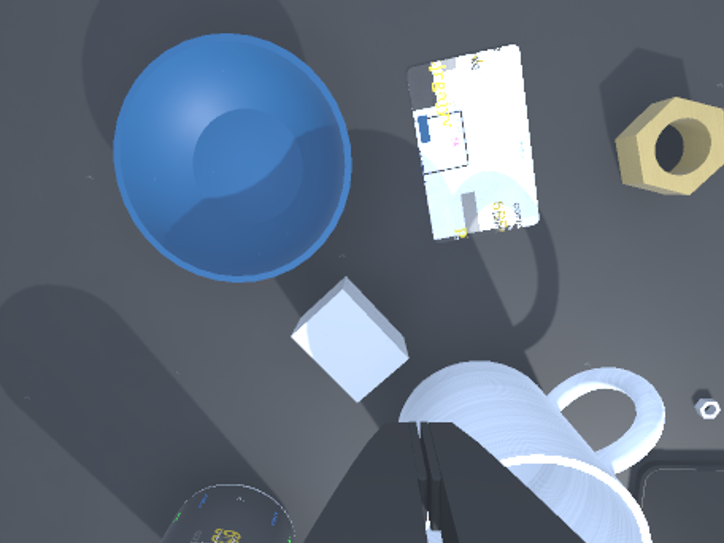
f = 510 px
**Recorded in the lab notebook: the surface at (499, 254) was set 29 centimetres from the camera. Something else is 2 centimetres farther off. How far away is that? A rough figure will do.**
31 centimetres

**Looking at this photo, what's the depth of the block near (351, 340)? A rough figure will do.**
26 centimetres

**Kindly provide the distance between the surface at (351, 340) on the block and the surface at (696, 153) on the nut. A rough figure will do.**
20 centimetres

